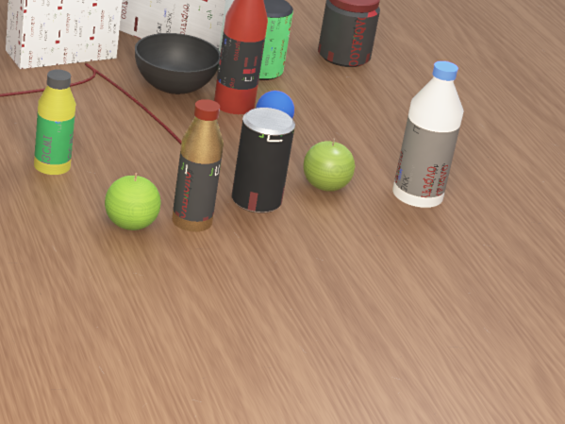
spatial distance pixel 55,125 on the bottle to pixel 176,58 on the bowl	1.2 feet.
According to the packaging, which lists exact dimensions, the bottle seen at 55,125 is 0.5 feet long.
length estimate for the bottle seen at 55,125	0.5 feet.
